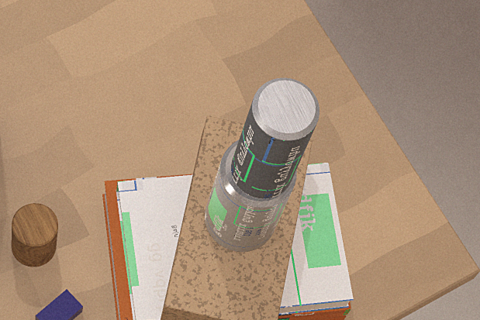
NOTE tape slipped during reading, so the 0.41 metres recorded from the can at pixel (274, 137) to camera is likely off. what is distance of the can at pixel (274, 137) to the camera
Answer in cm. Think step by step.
Physical size: about 5.1 cm
Edge pixels: (244, 125), (304, 151)
Apparent size = sqrt((304 - 244)^2 + (151 - 125)^2) = 65 px
Focal length: about 1640 px
Depth = focal length * physical size / apparent size = 1640 * 5.1 / 65 = 128.7 cm
